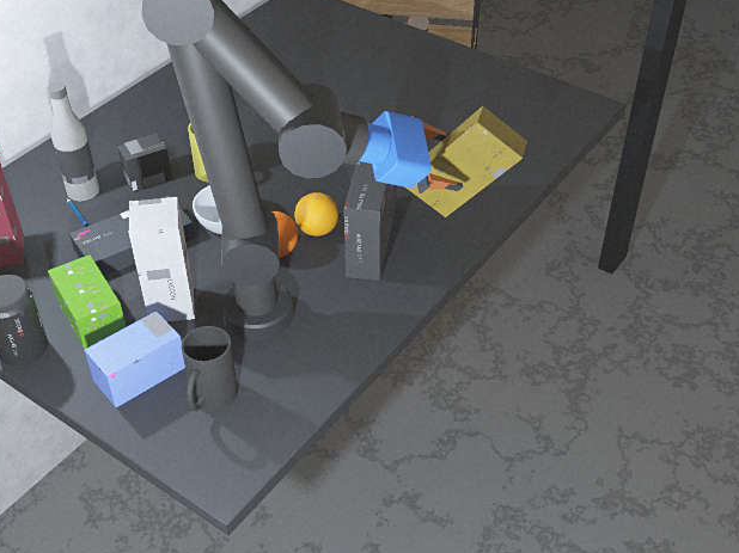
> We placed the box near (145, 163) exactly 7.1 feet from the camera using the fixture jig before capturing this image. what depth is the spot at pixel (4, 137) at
Approximately 7.5 feet
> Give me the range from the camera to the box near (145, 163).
7.1 feet
